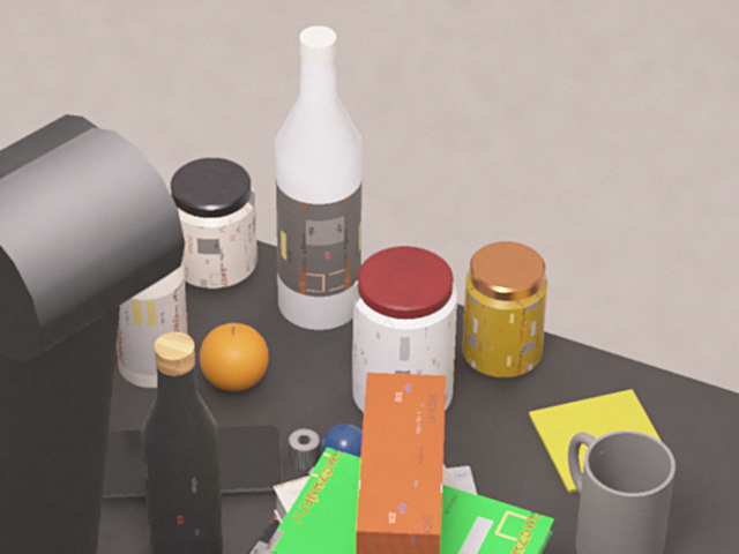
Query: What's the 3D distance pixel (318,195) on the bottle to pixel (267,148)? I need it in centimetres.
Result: Estimated: 145 cm.
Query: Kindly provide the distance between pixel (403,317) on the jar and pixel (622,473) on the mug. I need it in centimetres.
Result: Approximately 22 cm.
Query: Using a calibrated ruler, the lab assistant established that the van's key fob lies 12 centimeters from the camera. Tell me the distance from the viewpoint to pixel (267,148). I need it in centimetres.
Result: Approximately 352 cm.
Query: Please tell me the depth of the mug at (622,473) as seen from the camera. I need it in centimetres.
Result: The depth is 198 cm.
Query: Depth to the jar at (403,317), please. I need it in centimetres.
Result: About 201 cm from the camera.
